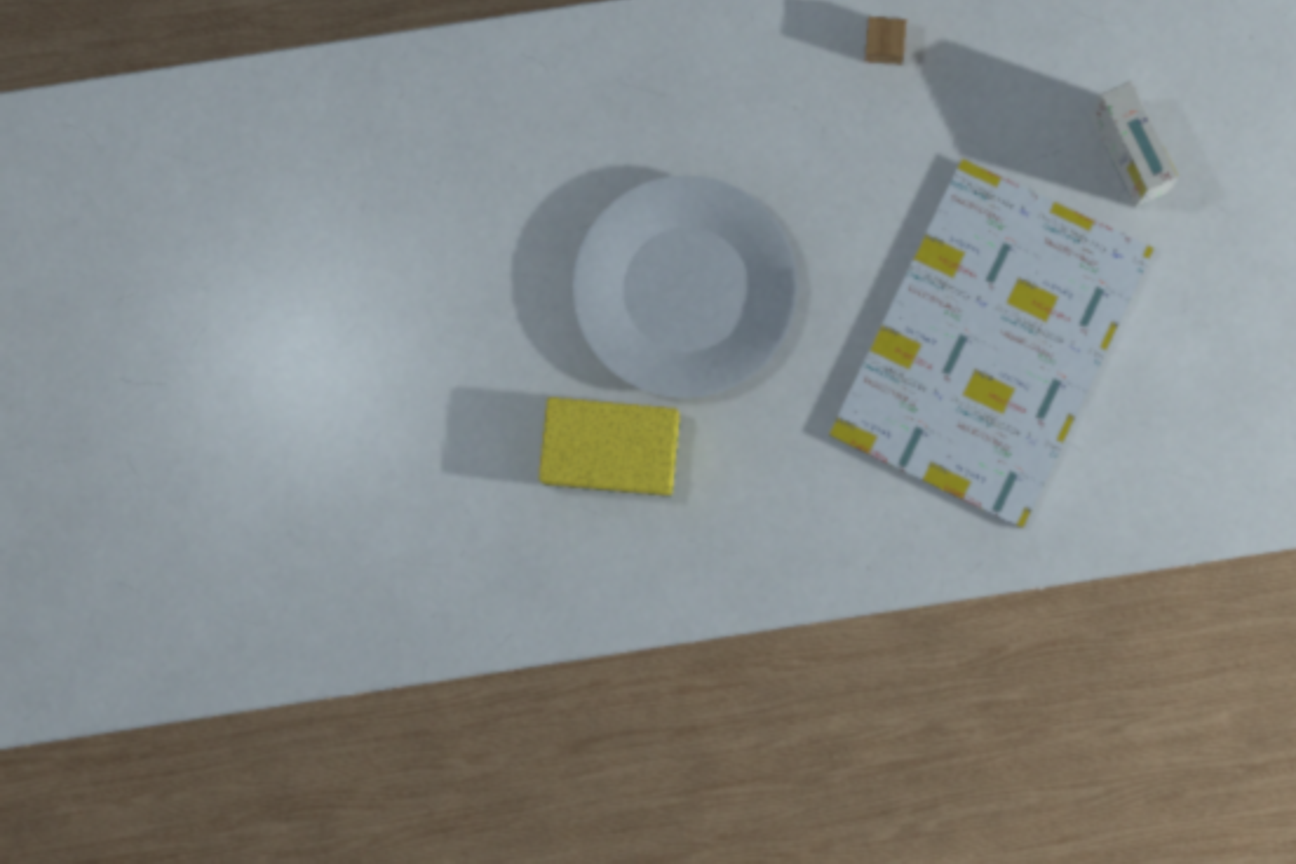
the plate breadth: 17 centimetres
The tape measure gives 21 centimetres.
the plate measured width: 21 centimetres
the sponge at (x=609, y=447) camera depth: 225 centimetres
